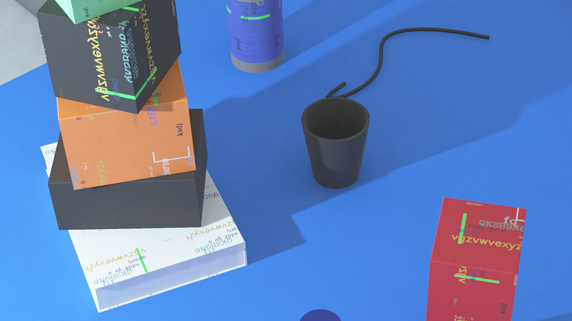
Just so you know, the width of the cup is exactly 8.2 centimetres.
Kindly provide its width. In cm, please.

8.2 centimetres

